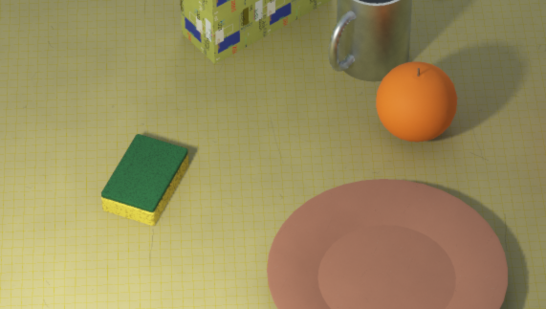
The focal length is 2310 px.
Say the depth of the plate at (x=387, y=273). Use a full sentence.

Seen from the camera, the plate at (x=387, y=273) lies at a depth of 2.29 m.

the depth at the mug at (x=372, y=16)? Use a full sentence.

The mug at (x=372, y=16) sits 2.39 m from the camera.

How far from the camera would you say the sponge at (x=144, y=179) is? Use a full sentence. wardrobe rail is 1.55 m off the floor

The depth of the sponge at (x=144, y=179) is 2.34 m.

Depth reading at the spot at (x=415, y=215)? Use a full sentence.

The distance from the camera to the spot at (x=415, y=215) is 2.33 m.

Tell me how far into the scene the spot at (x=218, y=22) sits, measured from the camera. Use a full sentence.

The distance between the lens and the spot at (x=218, y=22) is 2.44 m.

